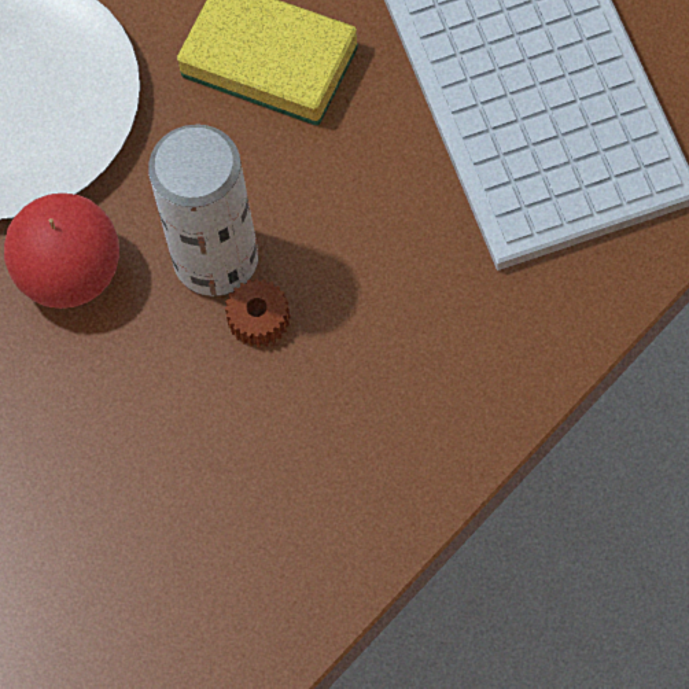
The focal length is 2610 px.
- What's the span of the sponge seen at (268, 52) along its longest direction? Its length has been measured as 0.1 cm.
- Roughly 0.1 meters. The 0.1 cm figure must have the wrong number or unit.
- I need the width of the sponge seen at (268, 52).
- 0.07 meters
